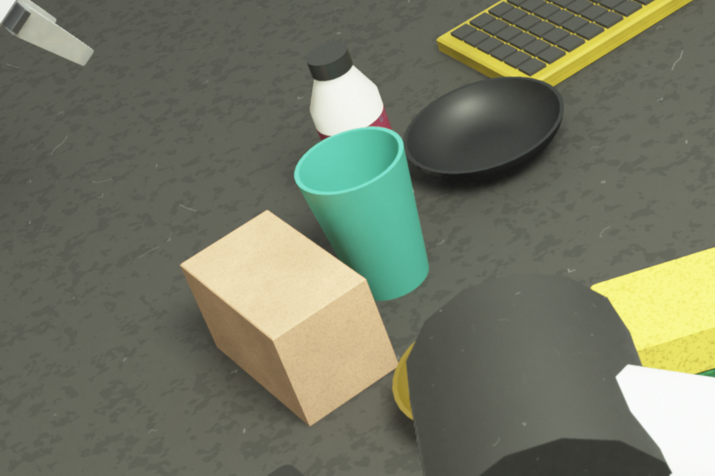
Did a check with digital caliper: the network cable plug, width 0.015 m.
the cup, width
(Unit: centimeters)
roughly 6.4 centimeters

